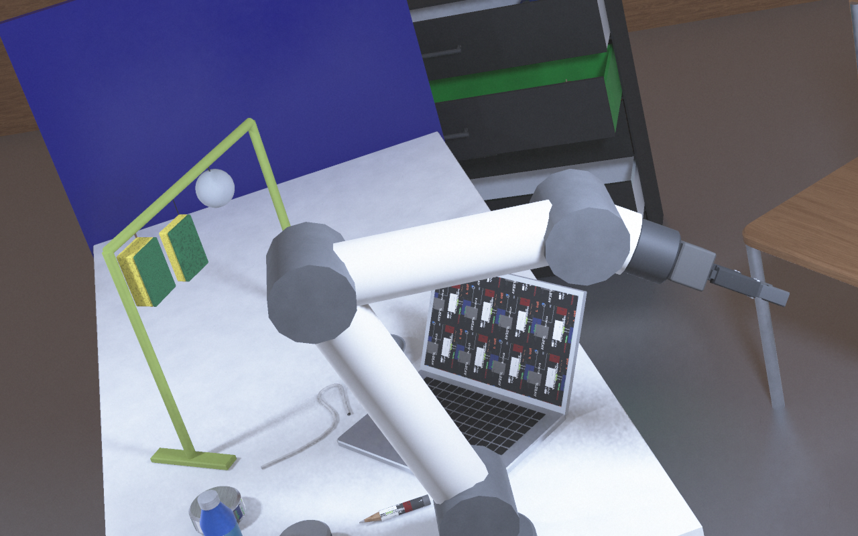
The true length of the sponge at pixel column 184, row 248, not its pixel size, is 0.3 ft.
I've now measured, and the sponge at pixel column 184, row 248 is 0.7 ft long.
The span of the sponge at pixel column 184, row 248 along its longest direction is 0.7 ft.
